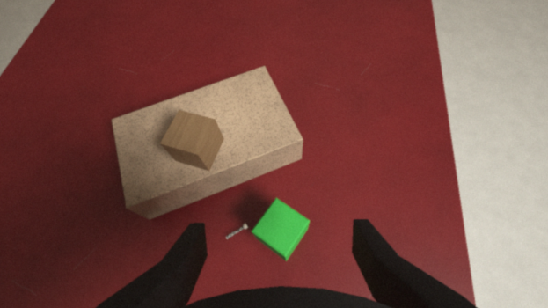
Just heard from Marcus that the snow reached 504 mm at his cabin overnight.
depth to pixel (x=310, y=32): 353 mm
